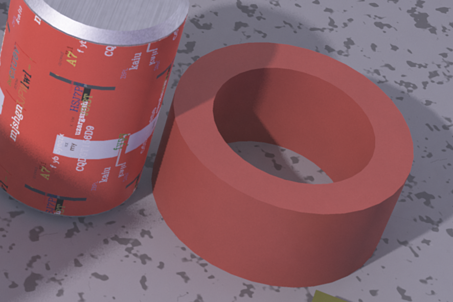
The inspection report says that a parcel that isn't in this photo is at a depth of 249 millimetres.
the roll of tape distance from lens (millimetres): 714
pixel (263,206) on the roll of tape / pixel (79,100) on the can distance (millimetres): 92
